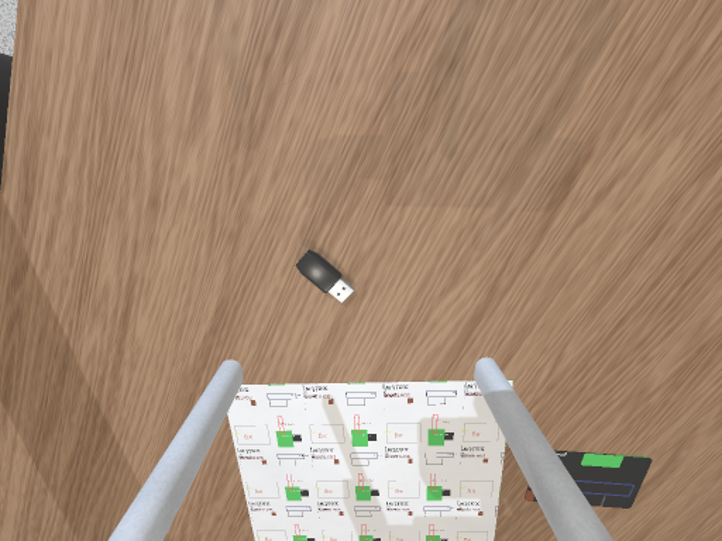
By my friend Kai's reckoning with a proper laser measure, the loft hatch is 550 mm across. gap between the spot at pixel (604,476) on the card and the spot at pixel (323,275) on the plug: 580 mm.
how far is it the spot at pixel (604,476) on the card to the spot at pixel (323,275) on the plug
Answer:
It's 580 mm, as stated.
